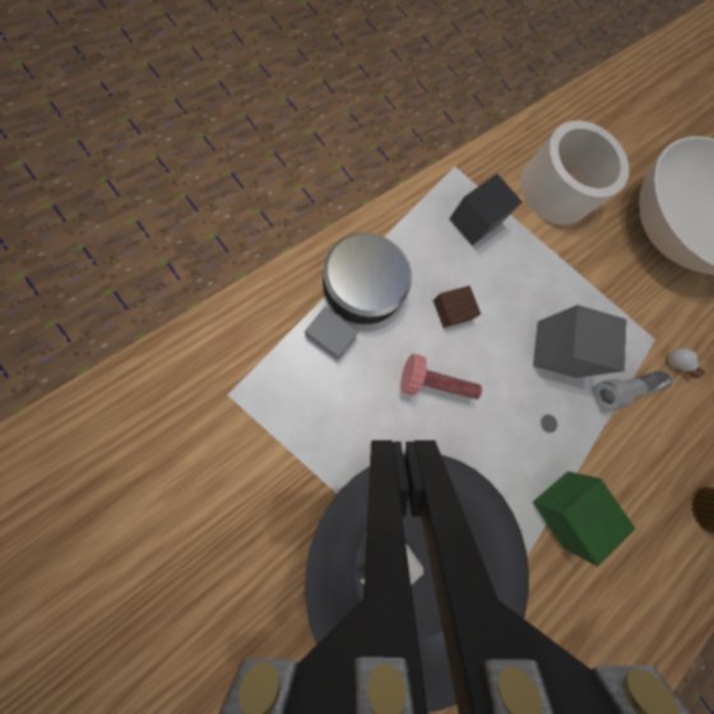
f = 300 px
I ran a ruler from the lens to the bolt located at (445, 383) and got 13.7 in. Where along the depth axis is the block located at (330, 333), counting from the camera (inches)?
13.8
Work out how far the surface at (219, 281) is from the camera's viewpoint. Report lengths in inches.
55.3
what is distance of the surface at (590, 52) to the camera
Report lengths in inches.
80.7
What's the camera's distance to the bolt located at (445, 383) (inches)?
13.7
